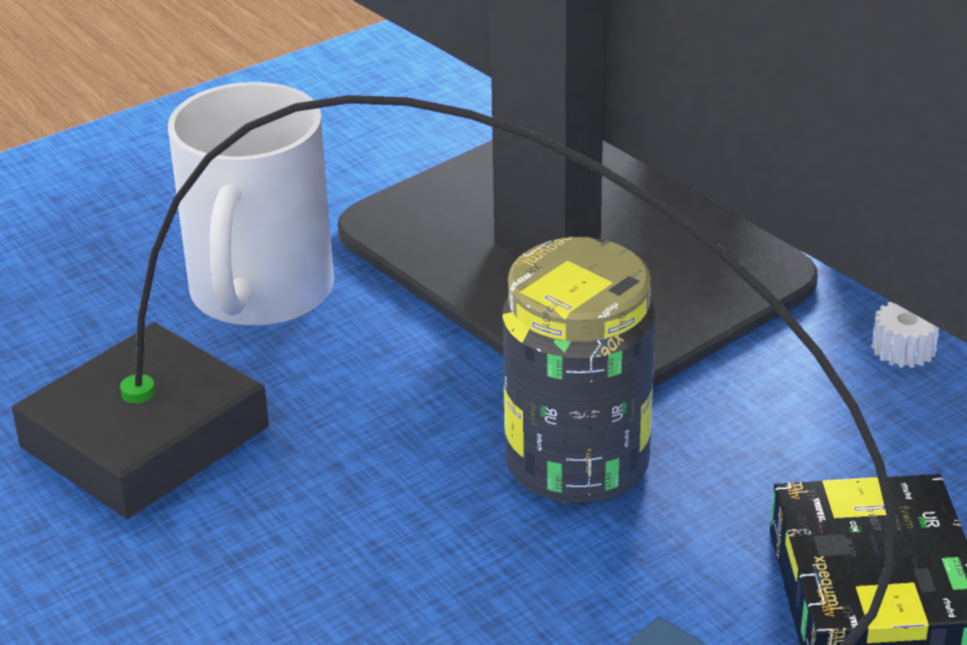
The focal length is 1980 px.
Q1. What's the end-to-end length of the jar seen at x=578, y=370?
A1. Approximately 11.8 cm.

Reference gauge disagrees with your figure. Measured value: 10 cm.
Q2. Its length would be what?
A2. It's 10 cm.

